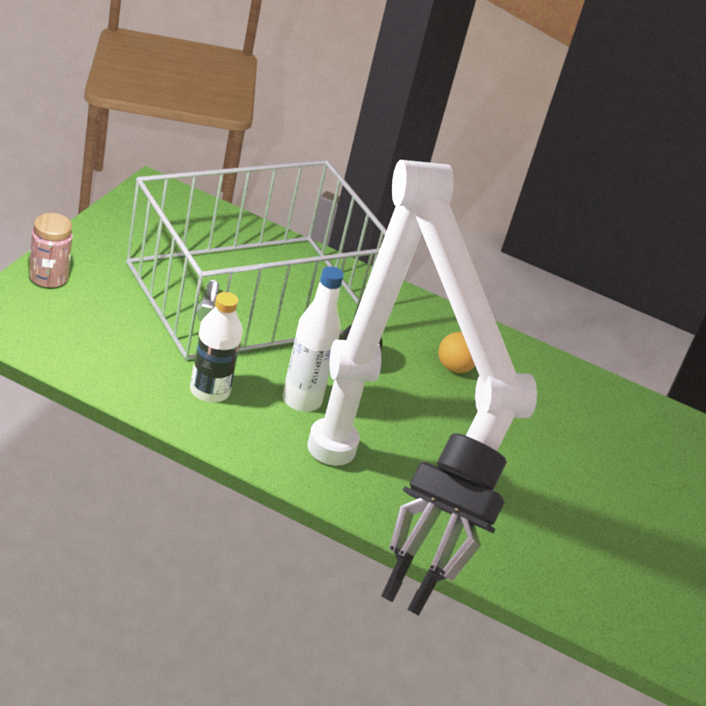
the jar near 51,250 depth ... 203 cm.
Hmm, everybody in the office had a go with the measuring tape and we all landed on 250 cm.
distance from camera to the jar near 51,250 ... 250 cm.
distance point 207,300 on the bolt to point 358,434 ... 43 cm.
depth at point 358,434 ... 236 cm.
